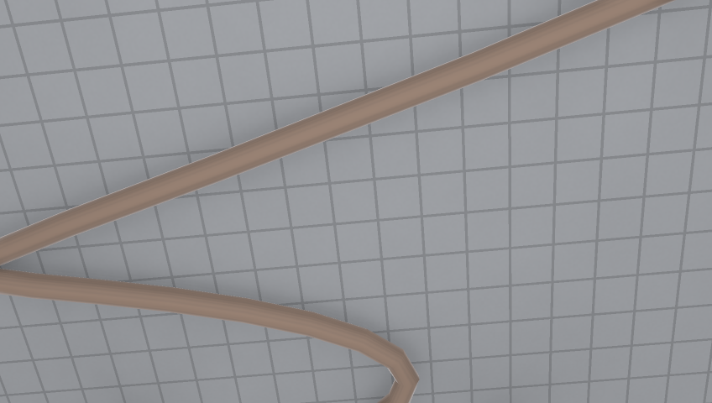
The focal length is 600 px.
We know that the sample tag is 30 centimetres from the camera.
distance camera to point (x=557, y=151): 13 centimetres
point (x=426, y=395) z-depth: 15.4 centimetres
